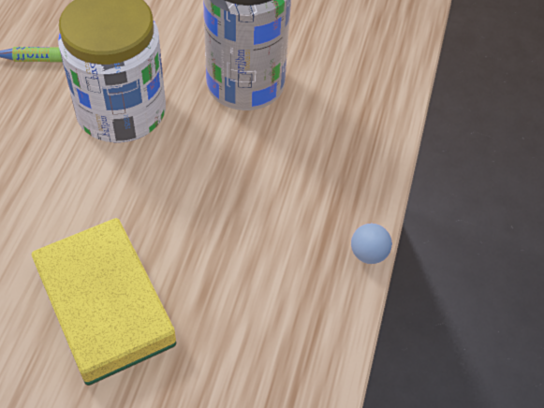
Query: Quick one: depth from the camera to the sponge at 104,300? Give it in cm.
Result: It's about 60.7 cm away.
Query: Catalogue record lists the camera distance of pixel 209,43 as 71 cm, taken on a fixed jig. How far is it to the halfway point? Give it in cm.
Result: That comes to 35.5 cm.
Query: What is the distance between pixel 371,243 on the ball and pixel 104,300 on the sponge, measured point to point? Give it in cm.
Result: It comes to 21.4 cm.
